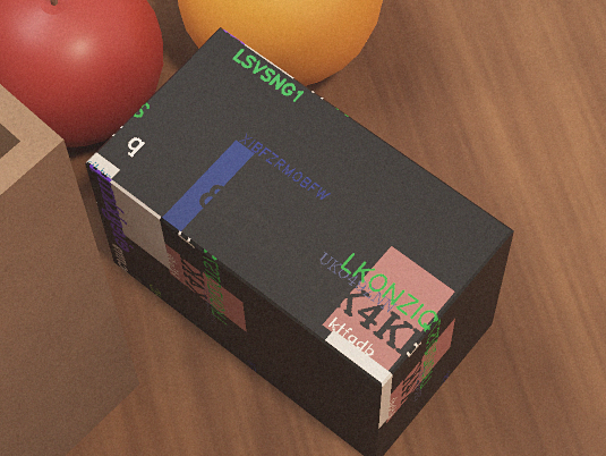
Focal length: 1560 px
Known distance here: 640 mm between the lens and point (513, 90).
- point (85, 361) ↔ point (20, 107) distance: 132 mm.
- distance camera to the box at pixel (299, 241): 520 mm.
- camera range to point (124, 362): 559 mm.
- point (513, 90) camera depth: 640 mm.
